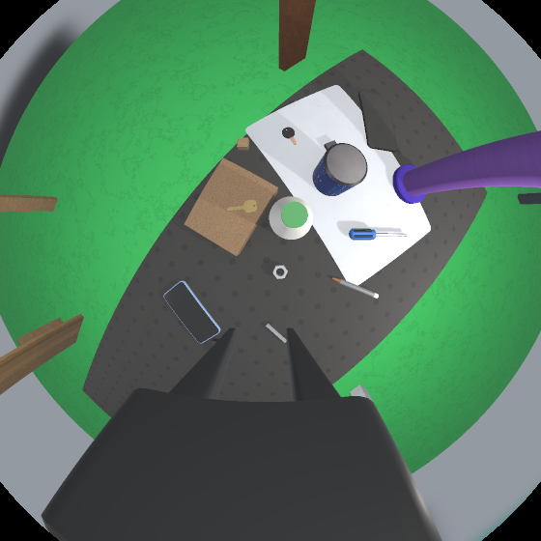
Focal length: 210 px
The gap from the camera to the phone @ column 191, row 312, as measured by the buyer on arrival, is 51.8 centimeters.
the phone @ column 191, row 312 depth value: 51.8 centimeters
